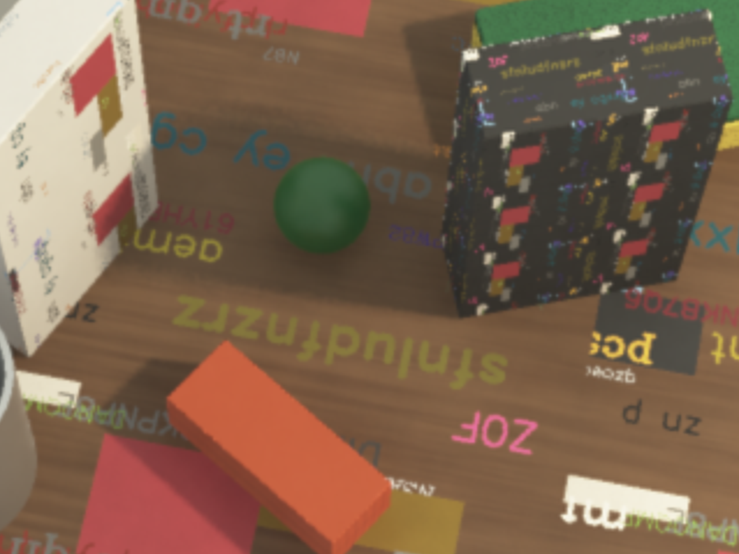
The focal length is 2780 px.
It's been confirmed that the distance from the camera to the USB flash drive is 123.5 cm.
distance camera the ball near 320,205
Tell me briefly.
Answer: Its depth is about 112.1 cm.
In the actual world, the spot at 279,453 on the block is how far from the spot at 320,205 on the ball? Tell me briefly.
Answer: Just about 10.4 cm.
